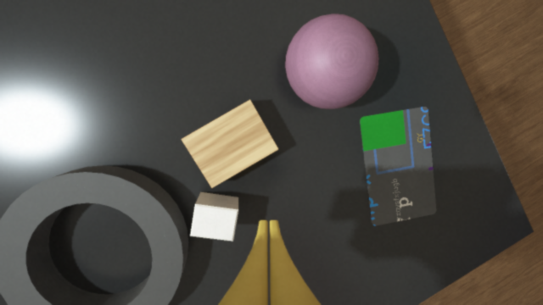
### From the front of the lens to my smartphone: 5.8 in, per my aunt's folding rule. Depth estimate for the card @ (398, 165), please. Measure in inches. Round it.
Approx. 9 in.

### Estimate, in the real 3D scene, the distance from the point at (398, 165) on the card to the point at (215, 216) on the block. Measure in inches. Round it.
Approx. 6 in.

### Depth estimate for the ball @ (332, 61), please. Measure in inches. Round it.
Approx. 7 in.

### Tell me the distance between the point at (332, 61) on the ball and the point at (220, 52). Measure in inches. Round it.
Approx. 3 in.

